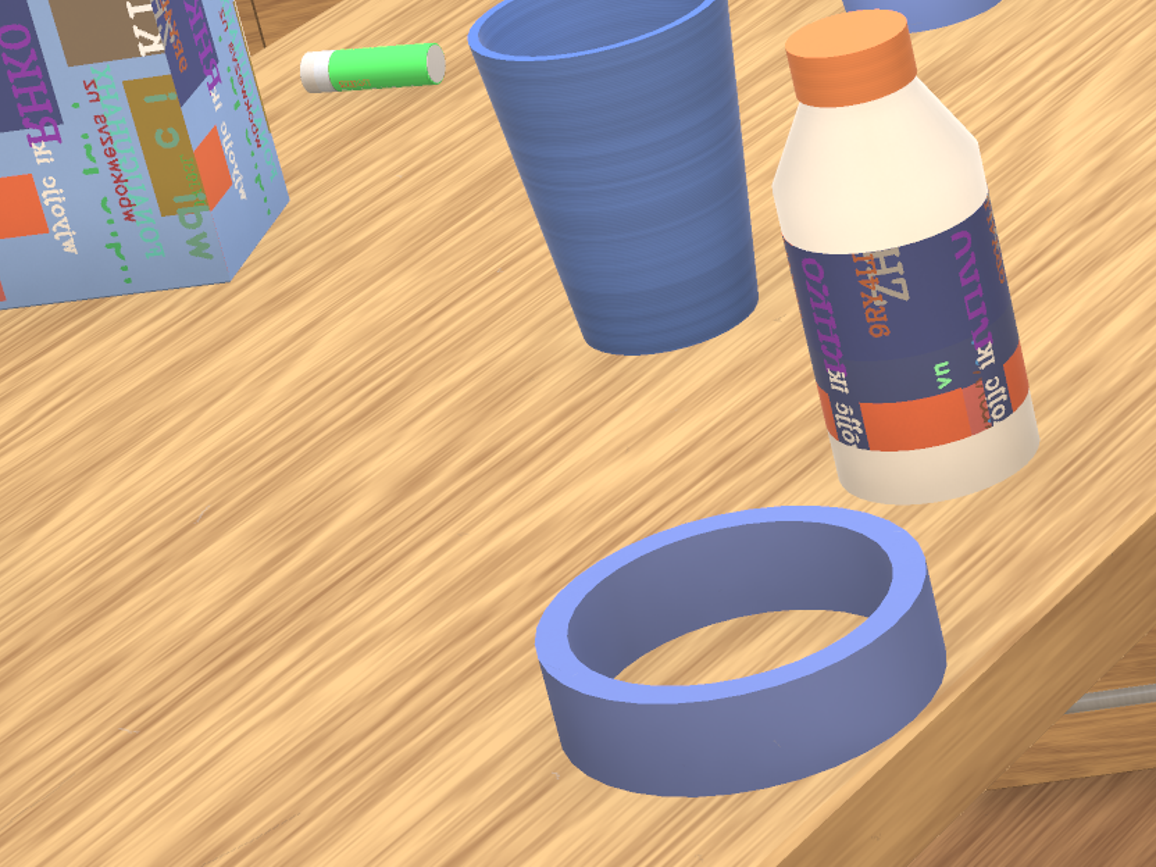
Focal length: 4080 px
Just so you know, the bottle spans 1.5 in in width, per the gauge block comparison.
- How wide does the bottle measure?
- 1.5 in.
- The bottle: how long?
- 3.6 in.
